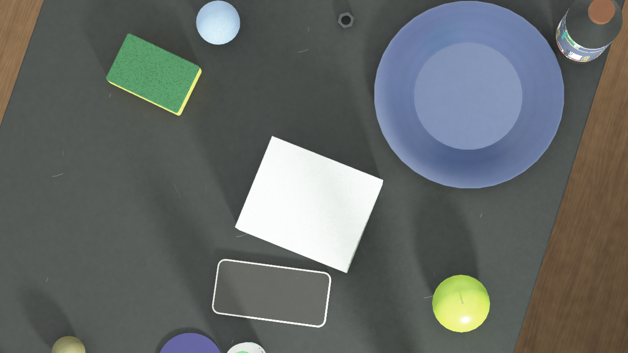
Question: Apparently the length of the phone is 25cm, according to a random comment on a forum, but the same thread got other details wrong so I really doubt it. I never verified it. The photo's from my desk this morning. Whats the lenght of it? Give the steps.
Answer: Depth: about 193.7 cm
Edge pixels: (215, 285), (328, 300)
Apparent size = sqrt((328 - 215)^2 + (300 - 285)^2) = 114 px
Focal length: about 1510 px
True size = depth * apparent size / focal length = 193.7 * 114 / 1510 = 14.6 cm
